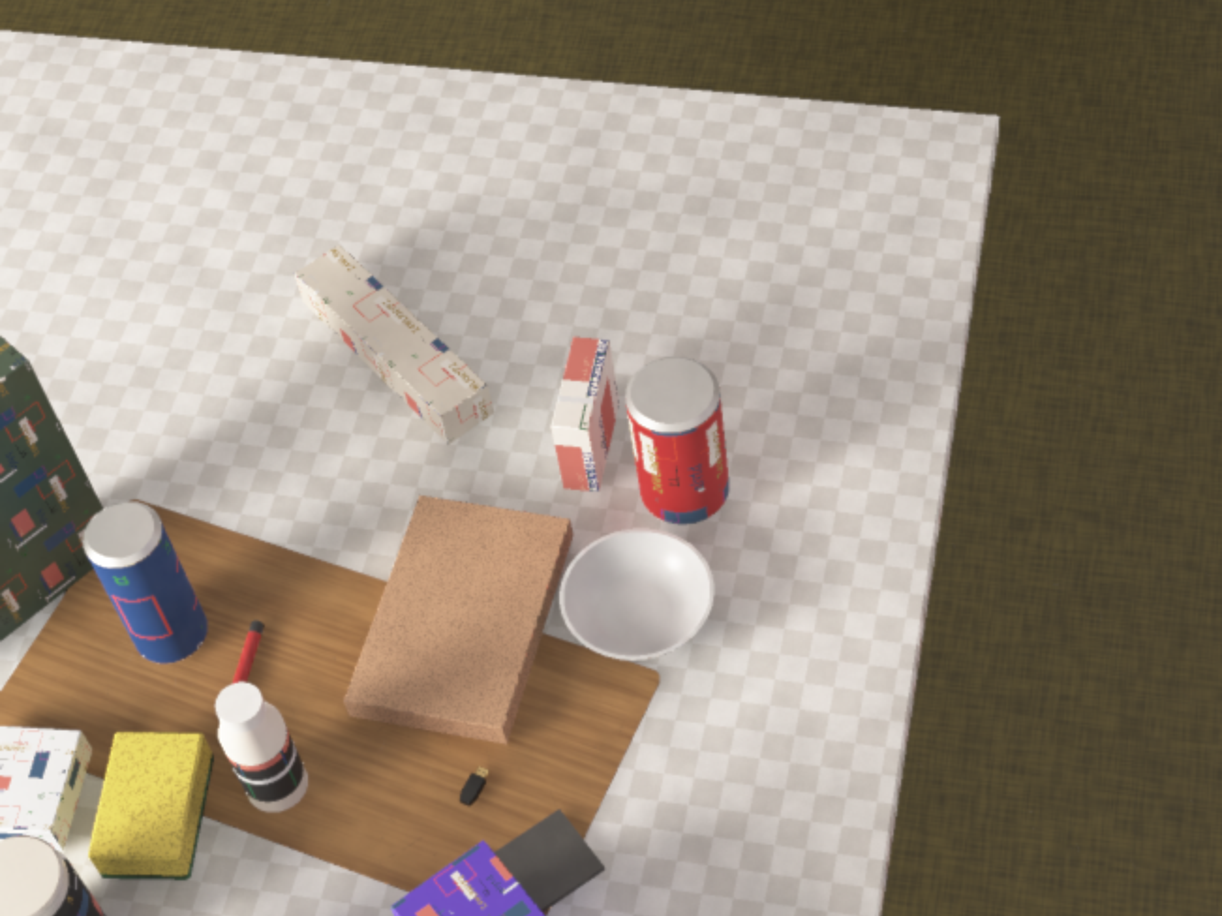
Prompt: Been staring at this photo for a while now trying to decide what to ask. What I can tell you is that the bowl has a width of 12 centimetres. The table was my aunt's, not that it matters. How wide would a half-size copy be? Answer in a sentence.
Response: That comes to 6 centimetres.

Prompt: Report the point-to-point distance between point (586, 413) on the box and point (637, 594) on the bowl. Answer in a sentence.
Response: Between point (586, 413) on the box and point (637, 594) on the bowl, the distance is 15 centimetres.

